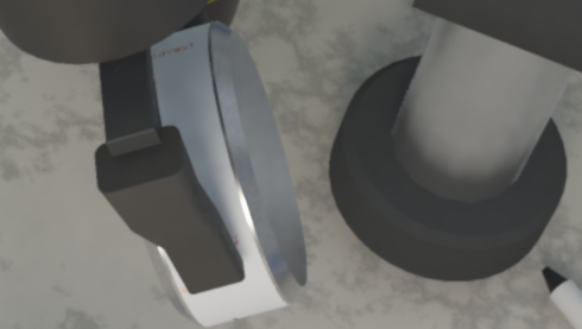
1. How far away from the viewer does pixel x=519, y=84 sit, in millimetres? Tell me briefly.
About 900 mm from the camera.
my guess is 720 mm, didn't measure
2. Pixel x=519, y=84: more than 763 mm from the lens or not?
Yes.
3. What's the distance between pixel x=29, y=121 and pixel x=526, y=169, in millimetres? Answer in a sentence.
My estimate is 213 mm.
